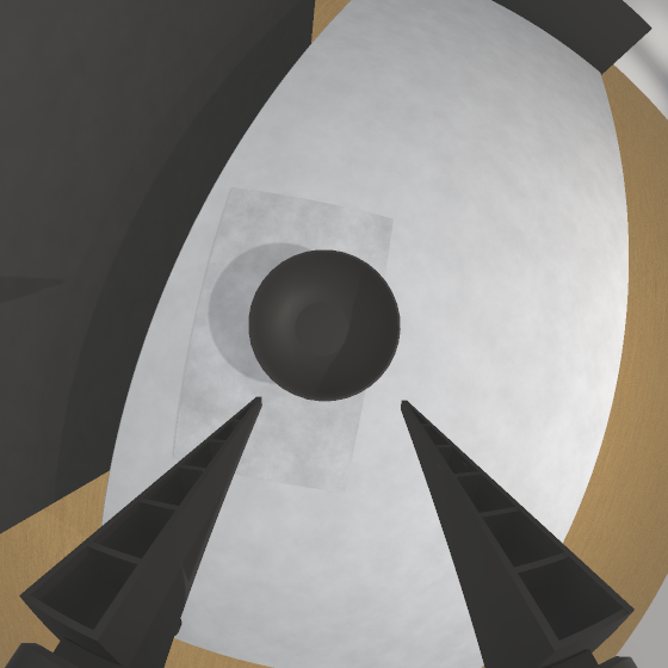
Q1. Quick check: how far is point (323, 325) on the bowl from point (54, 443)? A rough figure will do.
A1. 72 centimeters

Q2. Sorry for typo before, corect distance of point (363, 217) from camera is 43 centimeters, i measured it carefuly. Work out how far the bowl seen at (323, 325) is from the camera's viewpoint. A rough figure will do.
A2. 41 centimeters

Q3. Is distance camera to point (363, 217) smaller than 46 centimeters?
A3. yes

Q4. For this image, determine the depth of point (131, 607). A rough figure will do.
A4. 3 centimeters

